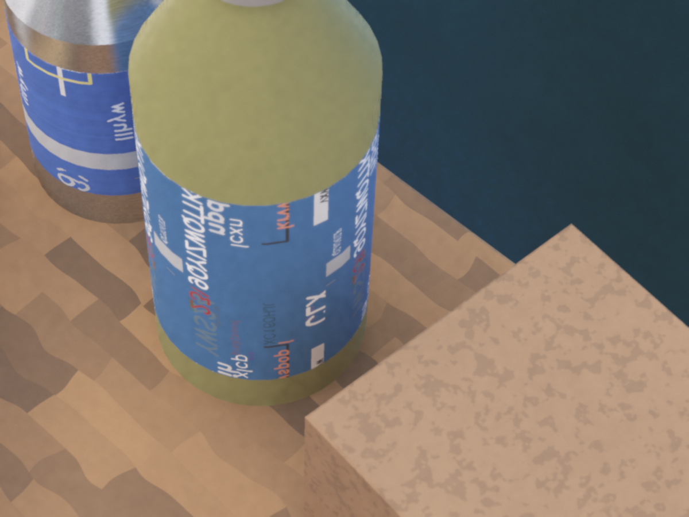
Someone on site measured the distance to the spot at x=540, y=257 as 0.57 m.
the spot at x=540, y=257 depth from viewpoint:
0.57 m.
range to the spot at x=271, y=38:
0.51 m.
